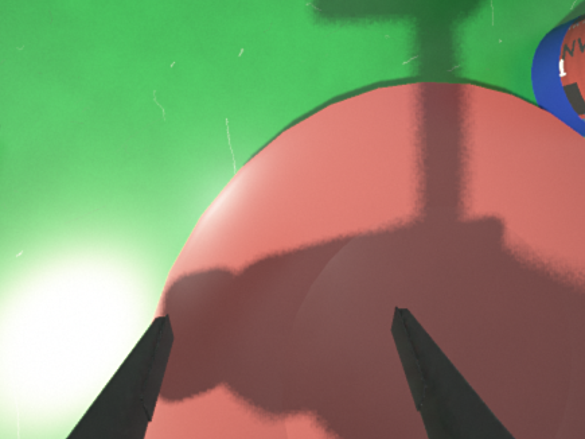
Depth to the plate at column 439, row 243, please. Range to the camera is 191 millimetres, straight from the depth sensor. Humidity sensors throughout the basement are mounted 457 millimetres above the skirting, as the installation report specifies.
191 millimetres.
